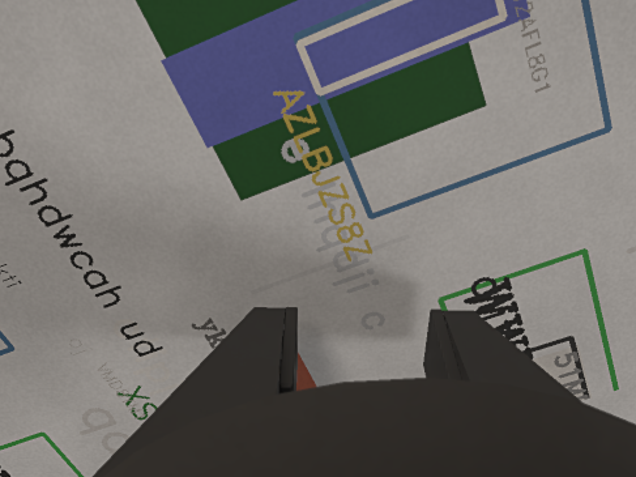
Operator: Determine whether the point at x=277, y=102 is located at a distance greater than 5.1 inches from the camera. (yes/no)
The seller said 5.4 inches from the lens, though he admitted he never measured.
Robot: No.
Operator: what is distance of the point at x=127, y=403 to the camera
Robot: Around 5.8 inches.
